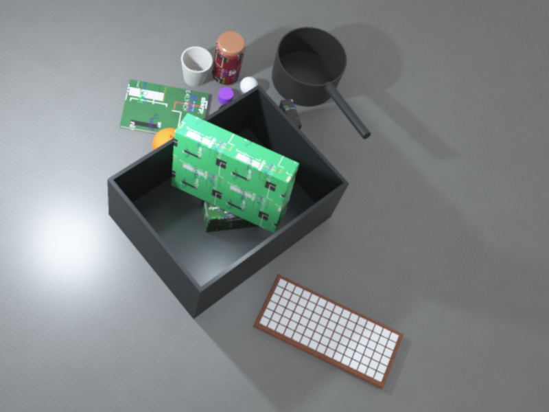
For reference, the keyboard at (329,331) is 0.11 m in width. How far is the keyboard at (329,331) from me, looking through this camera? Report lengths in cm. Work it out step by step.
Real span ≈ 11.0 cm (from the question)
Endpoints: (317, 358), (343, 305)
Apparent span = √((343 - 317)² + (358 - 305)²) = 59 px
Focal length ≈ 810 px
Distance from the camera = focal length × real span / apparent span = 810 × 11.0 / 59 = 151.0 cm
